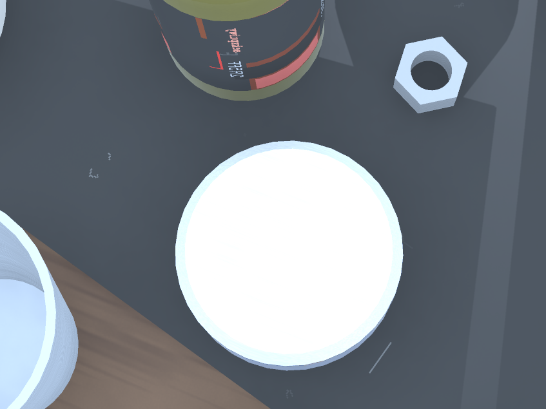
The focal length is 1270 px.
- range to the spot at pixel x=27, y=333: 50.1 centimeters
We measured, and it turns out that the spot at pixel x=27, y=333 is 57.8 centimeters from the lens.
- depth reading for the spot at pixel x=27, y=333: 57.8 centimeters
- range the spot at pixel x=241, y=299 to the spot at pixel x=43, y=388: 9.5 centimeters
